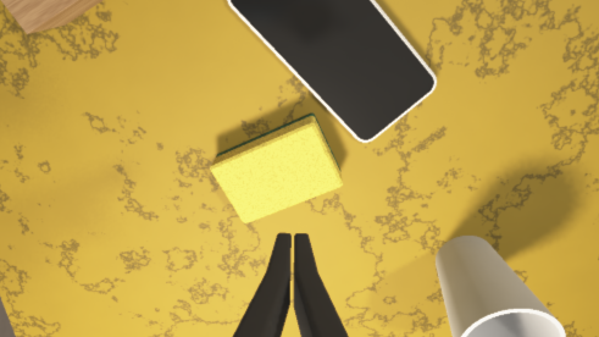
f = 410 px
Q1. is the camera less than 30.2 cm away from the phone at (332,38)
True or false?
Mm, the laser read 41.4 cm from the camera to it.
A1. false

